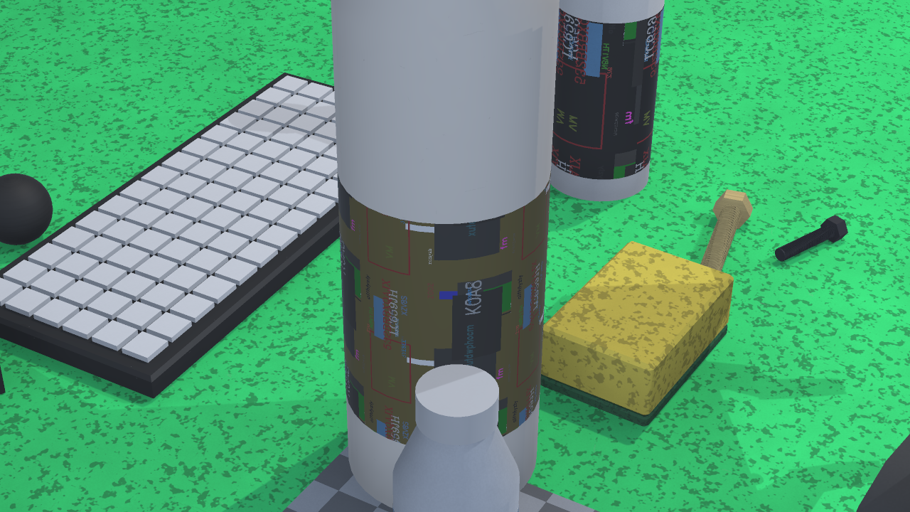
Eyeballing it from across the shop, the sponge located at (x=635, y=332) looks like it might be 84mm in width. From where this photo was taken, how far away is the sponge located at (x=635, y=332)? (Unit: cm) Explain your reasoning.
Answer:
Actual size ≈ 6.9 cm
Endpoints: (584, 286), (689, 376)
Size in the image = √((689 − 584)² + (376 − 286)²) = 138 px
Focal length ≈ 1560 px
Distance from the camera = focal length × actual size / size in the image = 1560 × 6.9 / 138 = 78.0 cm
